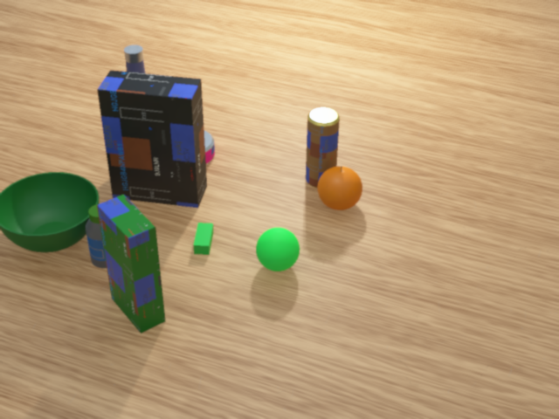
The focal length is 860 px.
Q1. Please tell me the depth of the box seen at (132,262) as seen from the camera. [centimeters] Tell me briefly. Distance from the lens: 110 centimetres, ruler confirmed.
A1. Using the given value, 110 centimetres.

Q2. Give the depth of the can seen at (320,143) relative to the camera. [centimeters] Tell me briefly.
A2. 138.3 centimetres from the camera.

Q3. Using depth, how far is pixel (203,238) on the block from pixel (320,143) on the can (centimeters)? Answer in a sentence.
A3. I get 24.6 centimetres.

